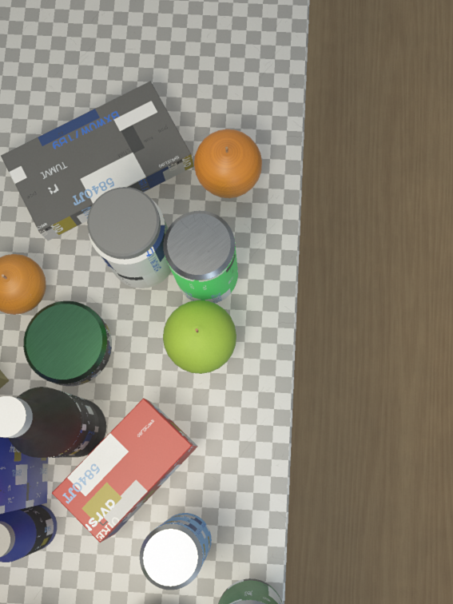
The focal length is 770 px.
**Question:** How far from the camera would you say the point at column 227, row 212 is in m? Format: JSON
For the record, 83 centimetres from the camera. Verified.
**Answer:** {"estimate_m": 0.83}

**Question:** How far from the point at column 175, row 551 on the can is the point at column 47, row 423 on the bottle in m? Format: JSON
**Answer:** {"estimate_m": 0.15}

